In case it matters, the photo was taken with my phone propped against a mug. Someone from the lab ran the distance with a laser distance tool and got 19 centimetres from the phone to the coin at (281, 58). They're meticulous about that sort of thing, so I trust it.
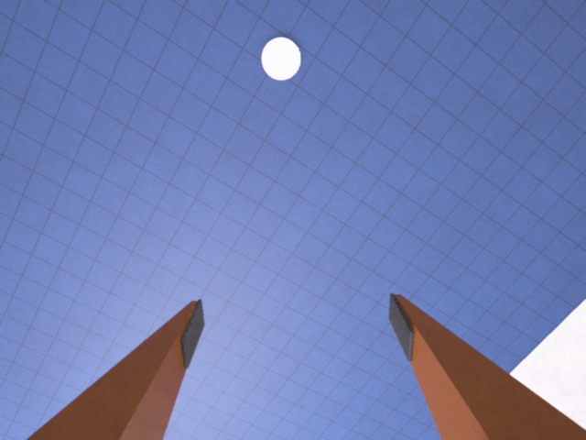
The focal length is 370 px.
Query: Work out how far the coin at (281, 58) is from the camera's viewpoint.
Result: 19 centimetres
